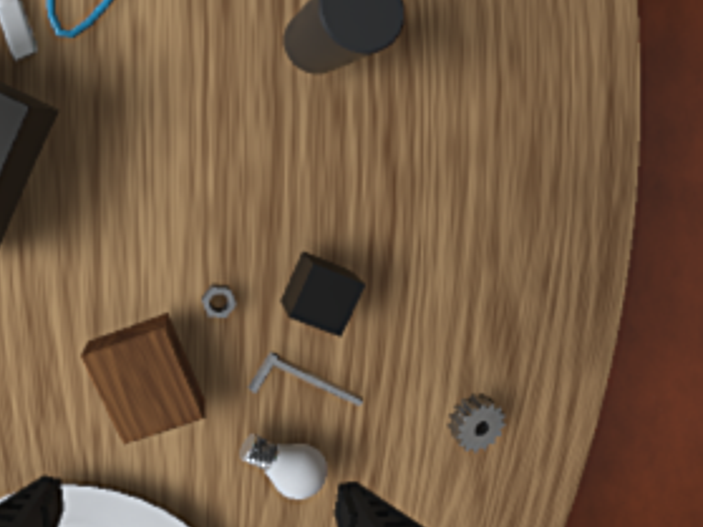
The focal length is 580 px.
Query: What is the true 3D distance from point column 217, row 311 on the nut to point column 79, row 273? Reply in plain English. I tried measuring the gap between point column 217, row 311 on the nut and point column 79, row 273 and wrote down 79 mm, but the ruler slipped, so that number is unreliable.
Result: 78 mm
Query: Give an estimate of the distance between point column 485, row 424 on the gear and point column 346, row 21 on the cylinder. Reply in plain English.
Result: Looks like 264 mm.
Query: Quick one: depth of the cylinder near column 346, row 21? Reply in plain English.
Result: 206 mm, roughly.
